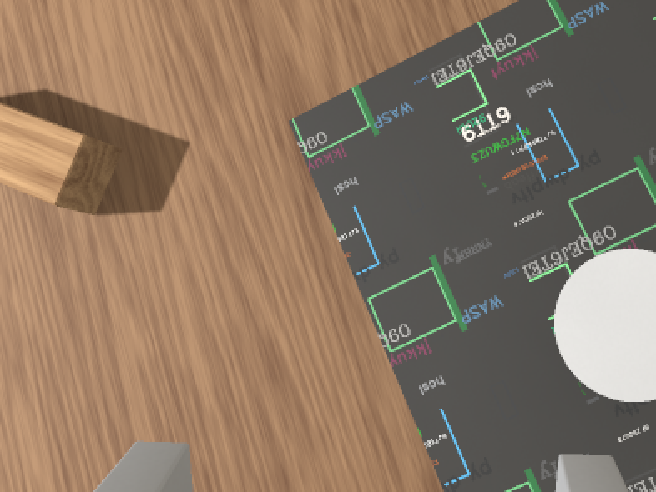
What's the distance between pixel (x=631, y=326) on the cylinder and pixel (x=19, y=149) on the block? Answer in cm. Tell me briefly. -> 23.3 centimetres
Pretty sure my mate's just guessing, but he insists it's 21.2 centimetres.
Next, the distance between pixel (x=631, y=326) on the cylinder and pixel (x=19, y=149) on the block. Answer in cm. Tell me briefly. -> Looks like 23.3 centimetres.
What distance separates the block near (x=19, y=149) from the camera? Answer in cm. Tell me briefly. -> The depth is 30.3 centimetres.
